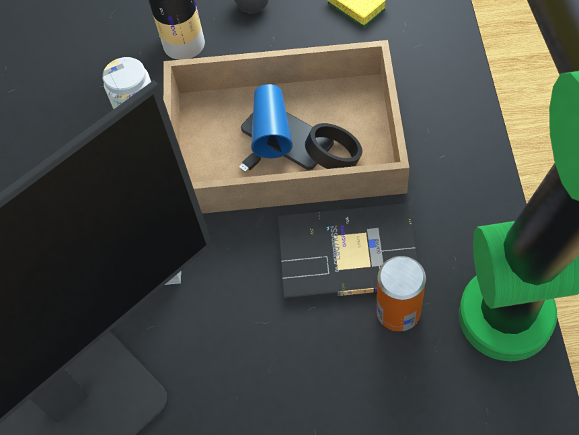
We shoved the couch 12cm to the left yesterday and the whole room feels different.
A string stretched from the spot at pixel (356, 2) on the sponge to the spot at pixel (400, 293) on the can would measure 63cm.
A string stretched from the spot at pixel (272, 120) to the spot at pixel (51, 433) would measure 57cm.
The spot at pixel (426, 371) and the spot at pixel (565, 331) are 82cm apart.
